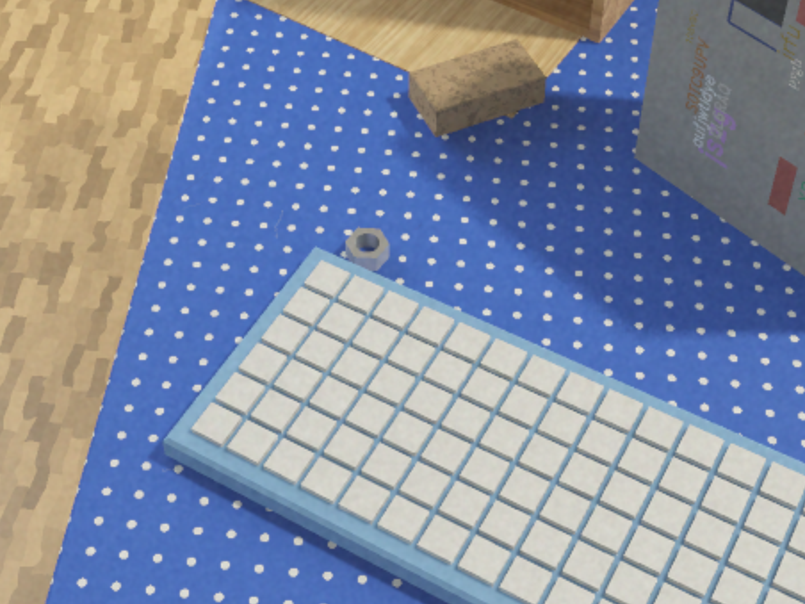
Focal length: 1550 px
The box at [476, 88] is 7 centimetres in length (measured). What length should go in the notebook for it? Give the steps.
Real size = 7.0 cm (your figure)
So the length is 7.0 cm.
